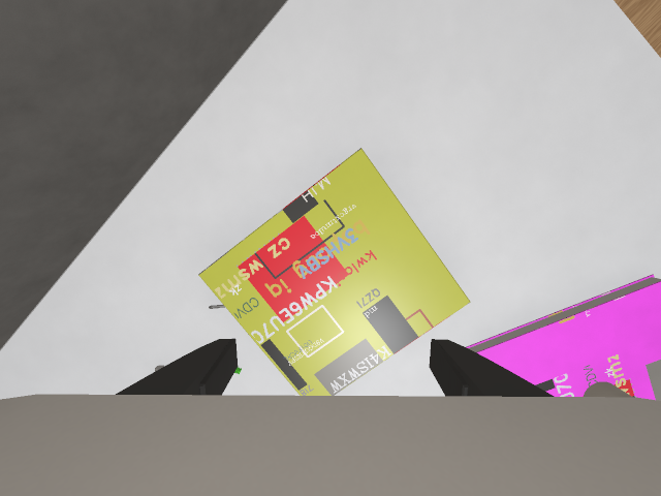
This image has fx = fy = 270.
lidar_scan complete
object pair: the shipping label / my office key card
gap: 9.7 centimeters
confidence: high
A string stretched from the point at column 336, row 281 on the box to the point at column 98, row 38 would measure 36 centimeters.
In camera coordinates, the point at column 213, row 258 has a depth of 24 centimeters.
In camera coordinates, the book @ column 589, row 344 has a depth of 24 centimeters.
